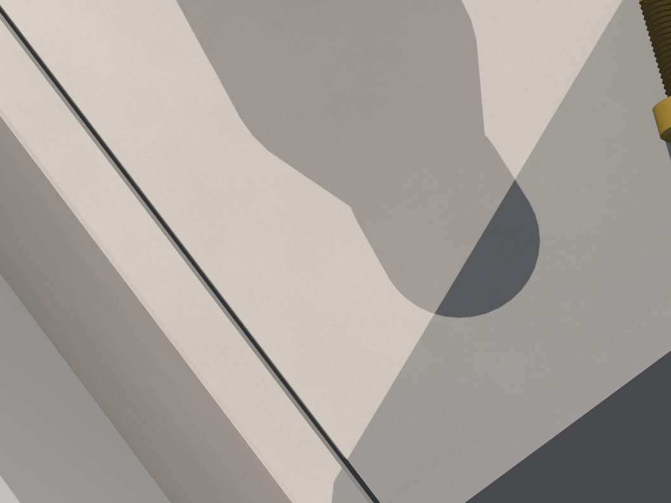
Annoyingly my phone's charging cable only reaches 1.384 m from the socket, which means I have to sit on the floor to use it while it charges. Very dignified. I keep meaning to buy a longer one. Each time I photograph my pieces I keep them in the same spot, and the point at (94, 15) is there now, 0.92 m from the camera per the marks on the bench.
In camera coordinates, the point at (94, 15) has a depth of 0.92 m.
